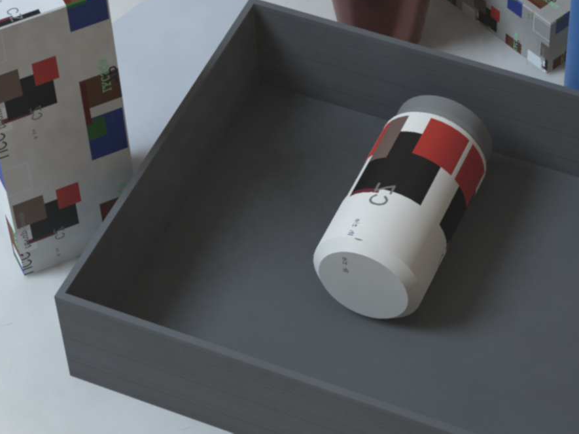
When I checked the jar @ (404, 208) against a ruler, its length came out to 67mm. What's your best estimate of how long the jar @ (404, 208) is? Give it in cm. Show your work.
Actual size = 6.7 cm (given)
No estimate is needed, so the answer is 6.7 cm.
